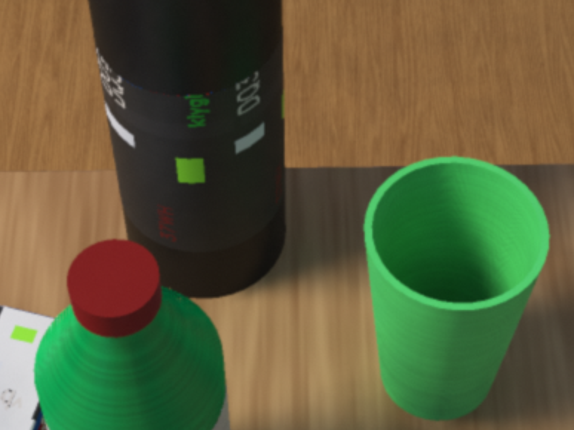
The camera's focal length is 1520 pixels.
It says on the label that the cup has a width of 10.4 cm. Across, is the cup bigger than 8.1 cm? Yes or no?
yes
